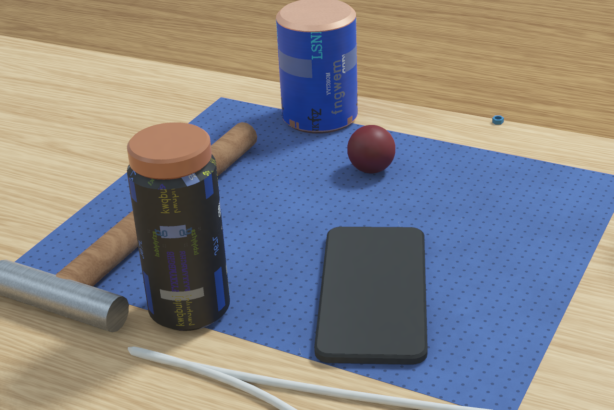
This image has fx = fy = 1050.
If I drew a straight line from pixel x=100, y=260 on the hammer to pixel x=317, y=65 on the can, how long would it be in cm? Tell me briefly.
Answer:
~28.7 cm
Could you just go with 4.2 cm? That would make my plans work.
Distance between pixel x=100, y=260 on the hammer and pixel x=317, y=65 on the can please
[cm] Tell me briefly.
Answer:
Just about 28.7 cm.
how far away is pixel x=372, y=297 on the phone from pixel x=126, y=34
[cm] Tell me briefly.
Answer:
approx 256.2 cm
